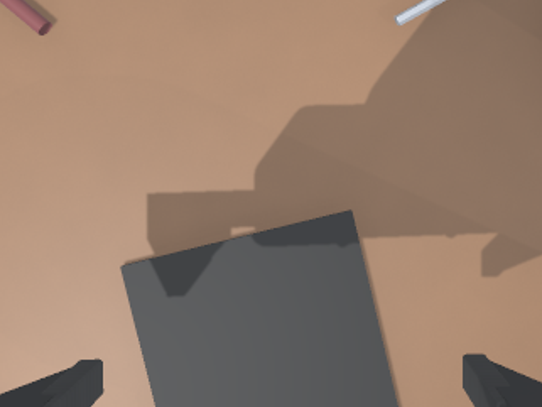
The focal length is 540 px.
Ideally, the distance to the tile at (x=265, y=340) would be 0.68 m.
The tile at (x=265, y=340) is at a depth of 0.2 m.
